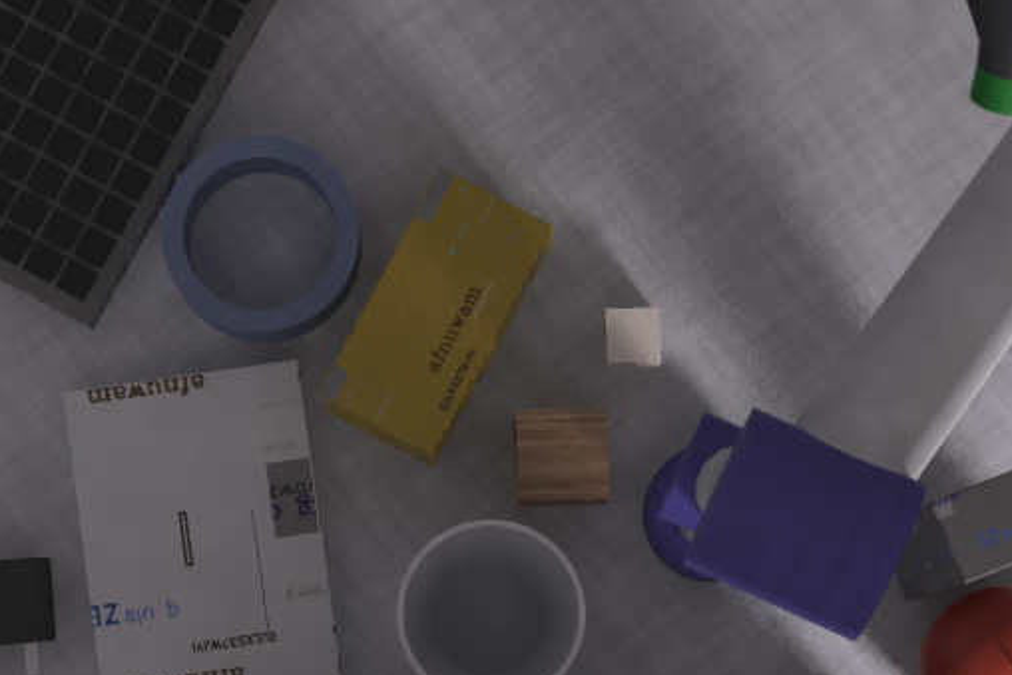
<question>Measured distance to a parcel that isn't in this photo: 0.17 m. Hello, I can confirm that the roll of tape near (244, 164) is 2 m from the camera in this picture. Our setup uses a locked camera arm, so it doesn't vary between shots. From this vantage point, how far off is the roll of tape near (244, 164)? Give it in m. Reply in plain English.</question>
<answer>Based on your figure, 2 m.</answer>
